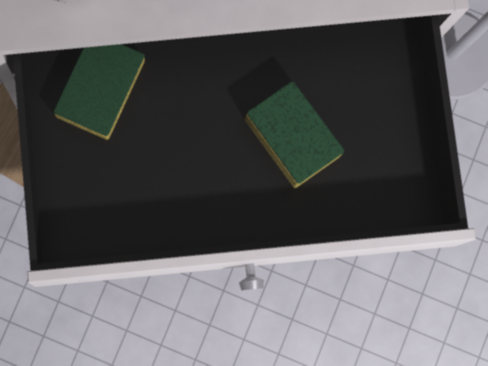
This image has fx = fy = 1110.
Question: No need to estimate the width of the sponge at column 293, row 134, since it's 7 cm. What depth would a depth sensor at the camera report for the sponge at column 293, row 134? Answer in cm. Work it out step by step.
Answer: Actual size ≈ 7.0 cm, as given
Opposite edges: (268, 152), (318, 116)
Size in pixels = √((318 − 268)² + (152 − 116)²) = 62 px
Distance = focal length × actual size / size in pixels = 1110 × 7.0 / 62 = 125.3 cm
